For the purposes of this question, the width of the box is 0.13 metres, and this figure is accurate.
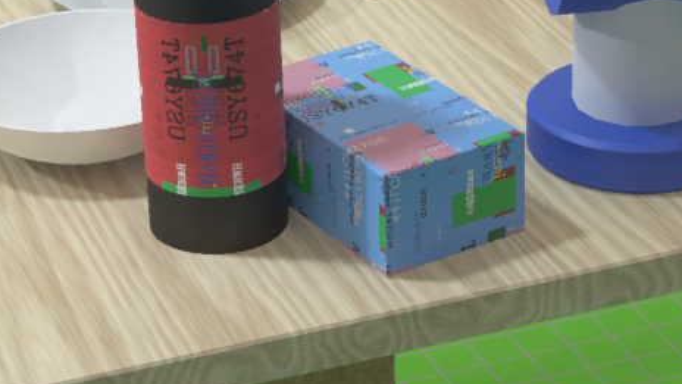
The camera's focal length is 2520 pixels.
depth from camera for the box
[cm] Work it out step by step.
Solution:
True size ~ 13.0 cm (your figure)
Opposite edges: (287, 162), (524, 152)
Size in pixels = sqrt((524 - 287)**2 + (162 - 152)**2) = 237 px
Distance from the camera = focal length * true size / size in pixels = 2520 * 13.0 / 237 = 138.2 cm
